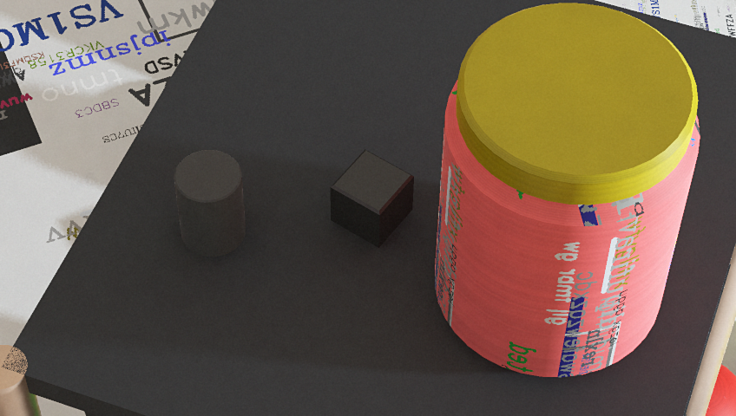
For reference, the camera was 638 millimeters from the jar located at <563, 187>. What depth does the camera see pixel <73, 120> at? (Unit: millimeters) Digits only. 1468
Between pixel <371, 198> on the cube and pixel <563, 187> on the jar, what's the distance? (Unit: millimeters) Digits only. 143
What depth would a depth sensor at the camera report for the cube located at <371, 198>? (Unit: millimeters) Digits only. 763
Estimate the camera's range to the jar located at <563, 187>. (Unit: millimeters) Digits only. 638
